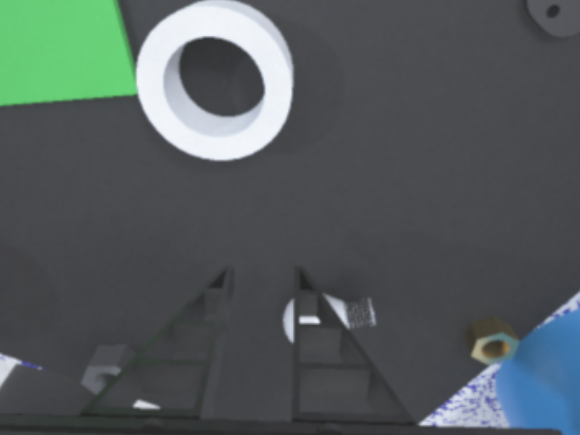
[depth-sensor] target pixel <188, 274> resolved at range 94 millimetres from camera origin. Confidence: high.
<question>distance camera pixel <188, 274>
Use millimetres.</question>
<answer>Using the given value, 94 millimetres.</answer>
